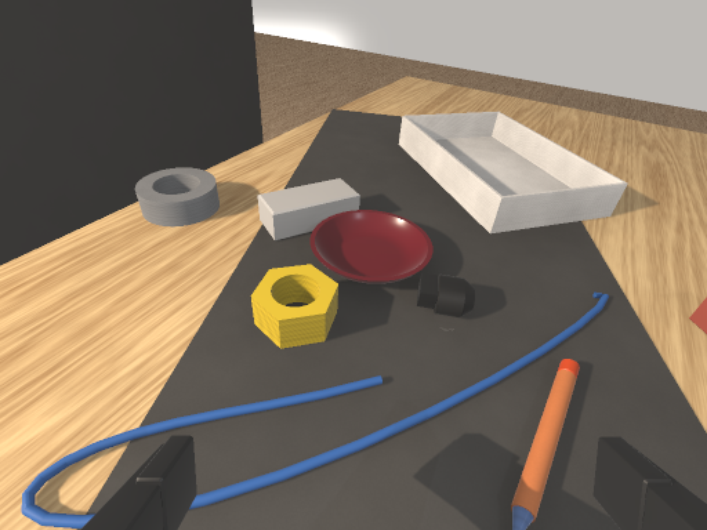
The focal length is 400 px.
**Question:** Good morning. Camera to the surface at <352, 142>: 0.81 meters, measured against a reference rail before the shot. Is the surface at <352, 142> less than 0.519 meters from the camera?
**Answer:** No.

